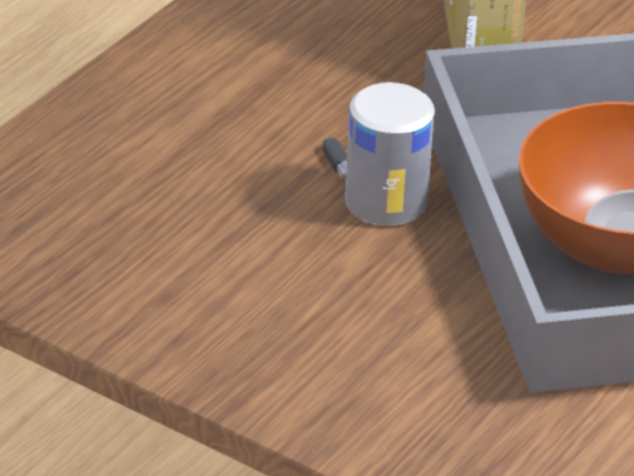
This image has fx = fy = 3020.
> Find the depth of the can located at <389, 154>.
The can located at <389, 154> is at a depth of 2.64 metres.
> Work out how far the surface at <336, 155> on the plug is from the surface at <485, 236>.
The distance from the surface at <336, 155> on the plug to the surface at <485, 236> is 0.2 metres.
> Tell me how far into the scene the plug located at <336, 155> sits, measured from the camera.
In camera coordinates, the plug located at <336, 155> has a depth of 2.75 metres.
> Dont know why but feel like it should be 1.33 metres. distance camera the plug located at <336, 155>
The range from the camera to the plug located at <336, 155> is 2.75 metres.
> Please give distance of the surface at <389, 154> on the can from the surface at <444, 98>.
The distance from the surface at <389, 154> on the can to the surface at <444, 98> is 0.12 metres.
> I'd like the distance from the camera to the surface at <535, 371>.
The surface at <535, 371> is at a depth of 2.5 metres.
